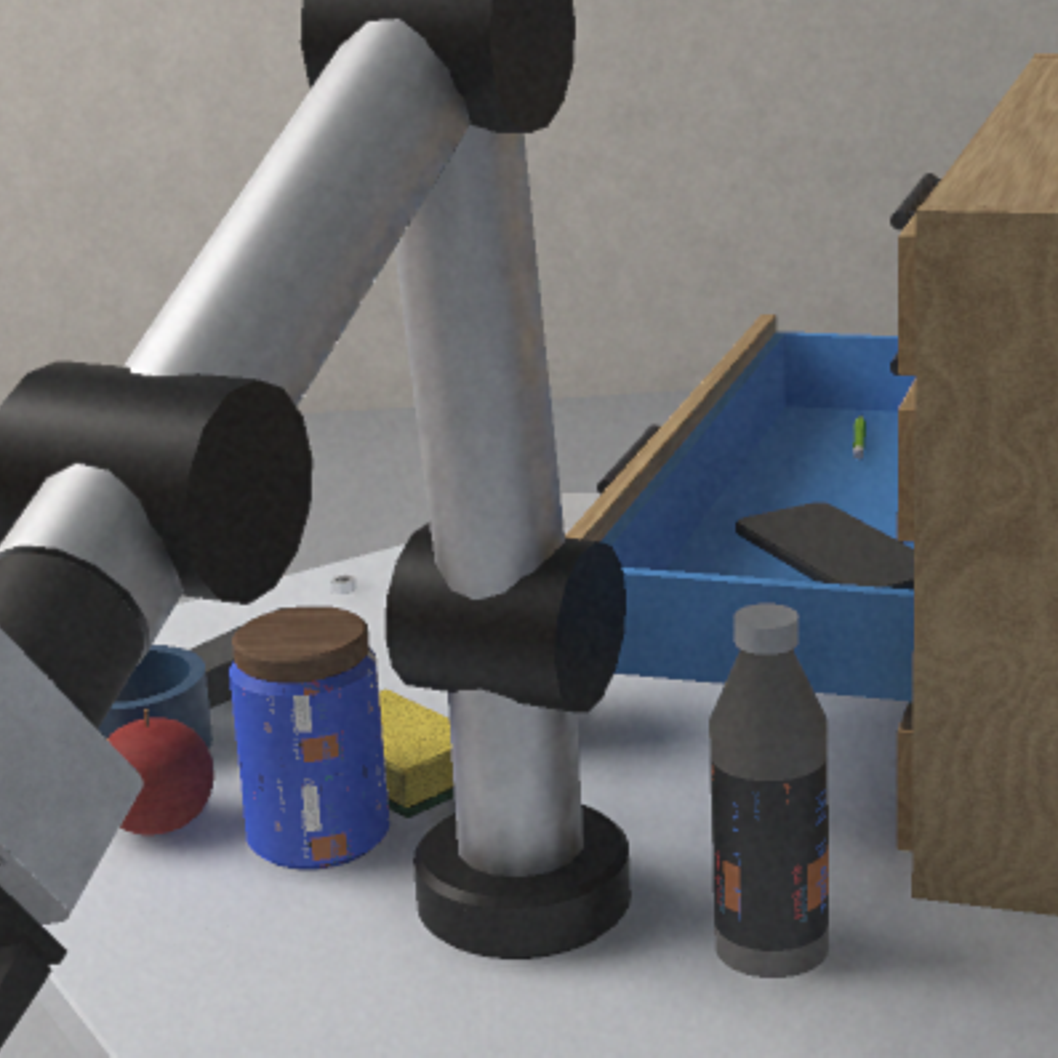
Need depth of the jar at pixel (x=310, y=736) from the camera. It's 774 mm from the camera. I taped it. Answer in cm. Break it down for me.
Distance = 77.4 cm (given)
There's nothing to calculate: the depth is 77.4 cm.
